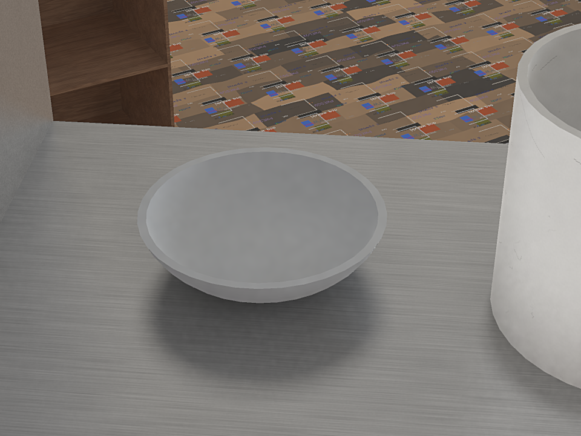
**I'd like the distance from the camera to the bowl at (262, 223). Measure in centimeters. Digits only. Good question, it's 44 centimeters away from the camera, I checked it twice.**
44

